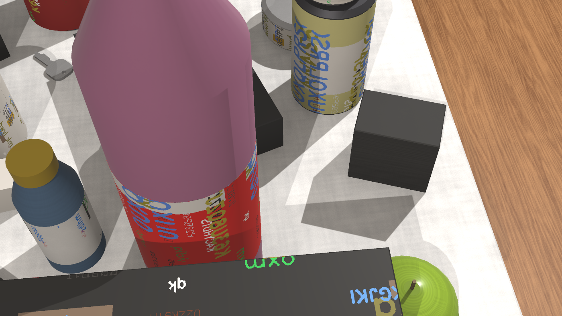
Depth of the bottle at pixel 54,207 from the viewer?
17.8 in

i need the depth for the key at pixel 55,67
25.2 in

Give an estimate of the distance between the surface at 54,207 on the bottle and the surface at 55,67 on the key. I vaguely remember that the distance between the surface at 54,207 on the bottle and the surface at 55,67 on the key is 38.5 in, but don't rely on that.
9.1 in

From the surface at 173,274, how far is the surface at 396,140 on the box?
9.3 in

